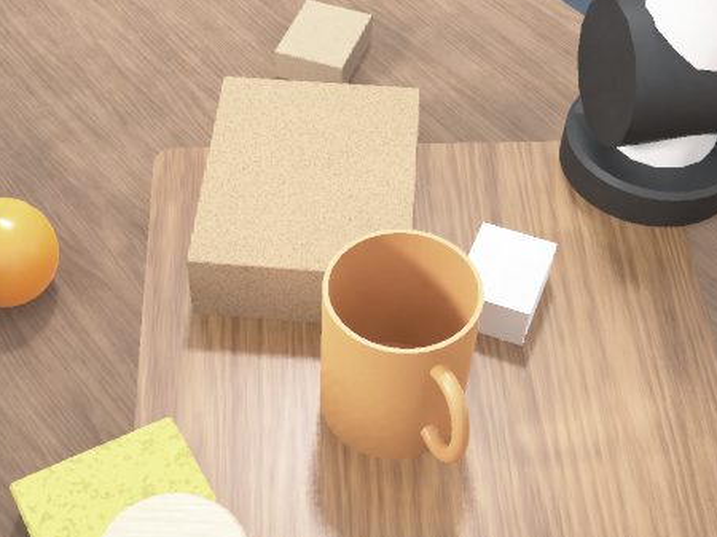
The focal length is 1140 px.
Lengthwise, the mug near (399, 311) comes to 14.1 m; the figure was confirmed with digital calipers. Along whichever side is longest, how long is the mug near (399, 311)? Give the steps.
14.1 m can't be right, so I'll go by the picture.
Distance ~ 68.9 cm
Endpoints: (390, 458), (407, 229)
Apparent span = sqrt((407 - 390)**2 + (458 - 229)**2) = 230 px
Physical span = distance * apparent span / focal length = 68.9 * 230 / 1140 = 13.9 cm
